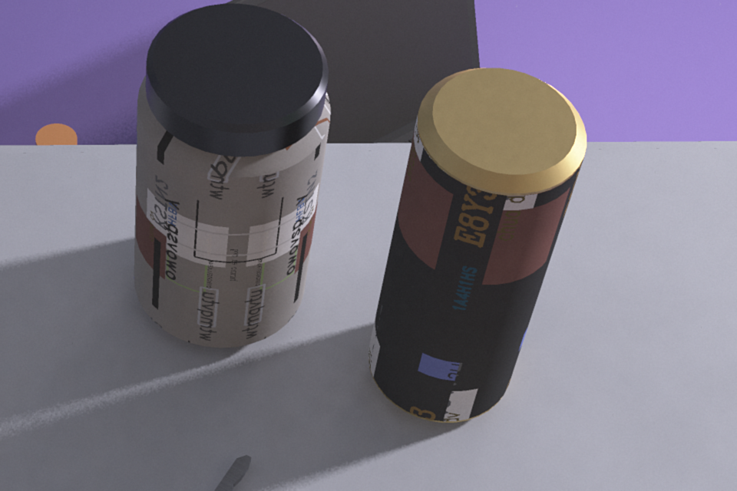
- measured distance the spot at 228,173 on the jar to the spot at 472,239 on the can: 0.081 m
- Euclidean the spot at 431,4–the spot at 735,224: 0.788 m
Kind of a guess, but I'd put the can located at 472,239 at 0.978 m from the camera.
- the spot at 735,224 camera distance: 0.676 m
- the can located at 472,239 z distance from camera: 0.514 m
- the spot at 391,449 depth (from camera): 0.588 m
